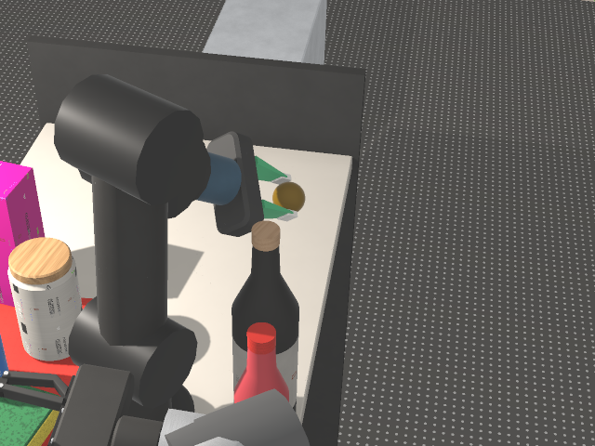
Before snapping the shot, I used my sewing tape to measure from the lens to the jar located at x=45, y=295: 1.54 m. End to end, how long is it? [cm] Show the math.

Depth = 154.0 cm (your figure)
Endpoints: (36, 238), (57, 359)
Size in pixels = √((57 − 36)² + (359 − 238)²) = 123 px
Focal length ≈ 1010 px
True size = depth × size in pixels ÷ focal length = 154.0 × 123 ÷ 1010 = 18.8 cm
